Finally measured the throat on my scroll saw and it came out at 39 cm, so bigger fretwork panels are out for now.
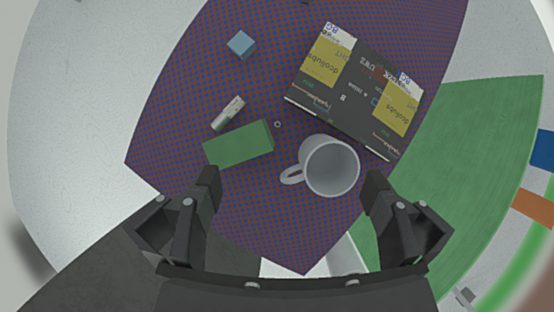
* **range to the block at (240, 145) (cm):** 28.7
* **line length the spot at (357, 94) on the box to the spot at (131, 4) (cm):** 173.7
